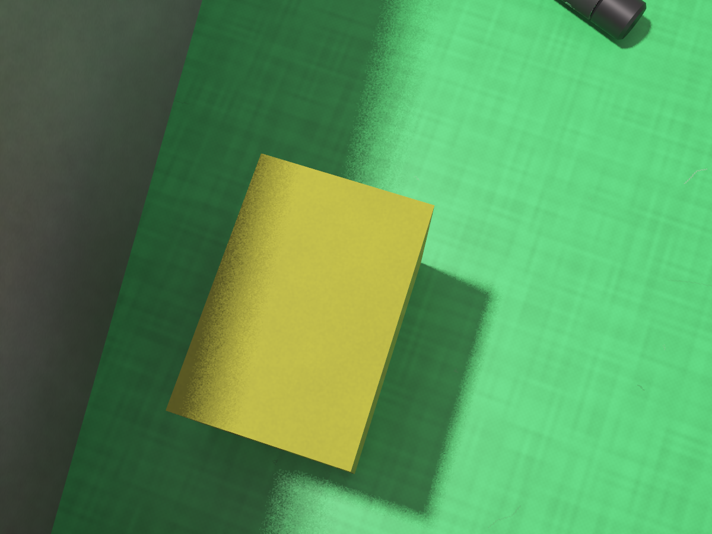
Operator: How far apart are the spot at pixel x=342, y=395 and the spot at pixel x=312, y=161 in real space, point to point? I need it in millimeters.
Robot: ~92 millimetres
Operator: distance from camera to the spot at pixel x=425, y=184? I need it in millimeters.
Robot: ~252 millimetres
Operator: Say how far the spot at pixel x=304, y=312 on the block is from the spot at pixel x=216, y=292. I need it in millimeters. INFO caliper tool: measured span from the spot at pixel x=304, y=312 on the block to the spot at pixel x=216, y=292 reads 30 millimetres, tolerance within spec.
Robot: 30 millimetres
